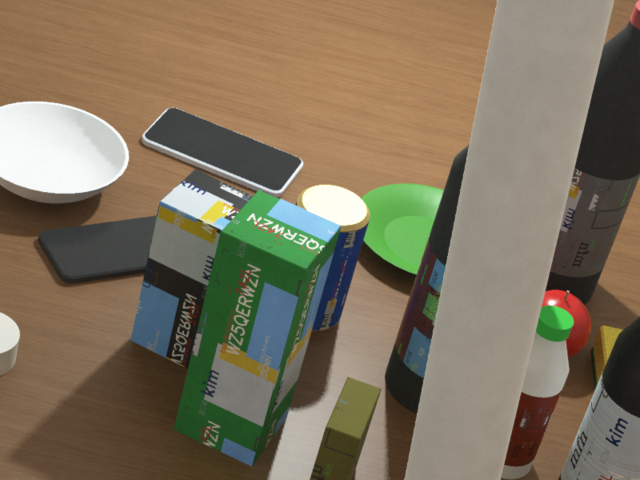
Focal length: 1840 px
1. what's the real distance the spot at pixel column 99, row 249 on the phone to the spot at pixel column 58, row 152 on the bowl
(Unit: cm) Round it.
15 centimeters.
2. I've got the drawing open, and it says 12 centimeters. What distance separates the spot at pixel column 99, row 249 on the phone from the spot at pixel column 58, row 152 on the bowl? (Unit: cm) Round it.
12 centimeters.
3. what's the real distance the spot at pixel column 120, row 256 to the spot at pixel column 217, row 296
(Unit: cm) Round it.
21 centimeters.
